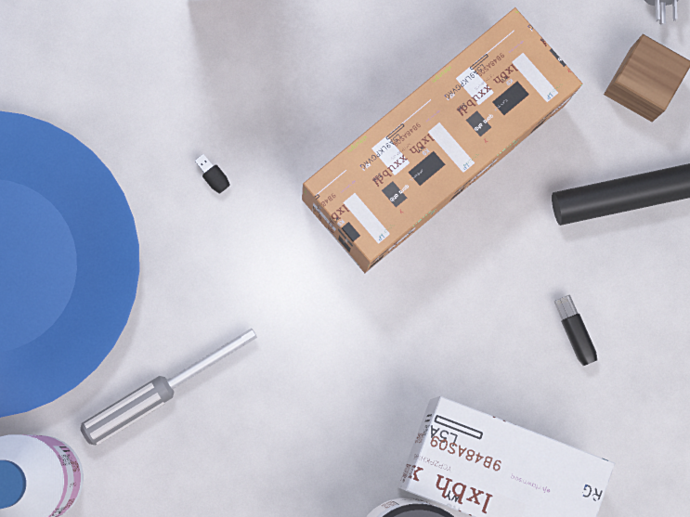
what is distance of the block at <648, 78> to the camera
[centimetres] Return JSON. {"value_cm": 107.6}
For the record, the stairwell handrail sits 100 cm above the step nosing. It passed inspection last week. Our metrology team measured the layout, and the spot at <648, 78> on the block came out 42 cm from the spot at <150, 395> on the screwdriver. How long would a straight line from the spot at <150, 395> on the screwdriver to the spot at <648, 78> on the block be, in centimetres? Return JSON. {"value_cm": 42}
